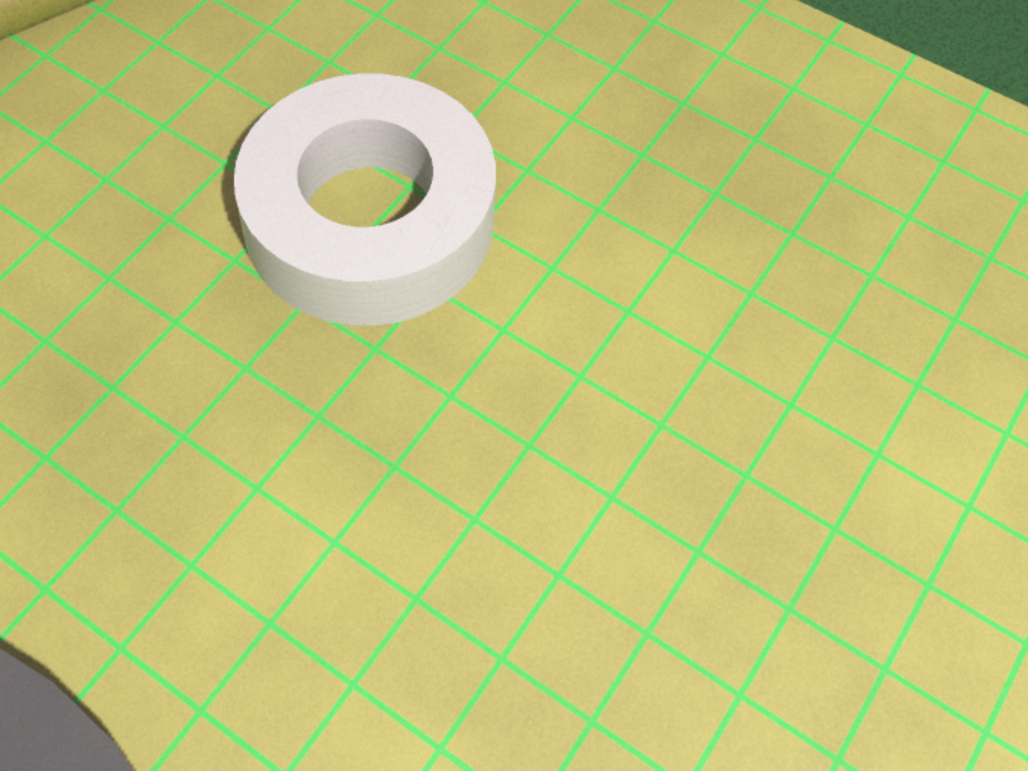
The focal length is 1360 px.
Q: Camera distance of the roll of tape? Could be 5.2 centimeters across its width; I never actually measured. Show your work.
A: True size ≈ 5.9 cm
Endpoints: (236, 199), (493, 199)
Apparent size = 493 − 236 = 257 px
Depth = focal length × true size / apparent size = 1360 × 5.9 / 257 = 31.2 cm
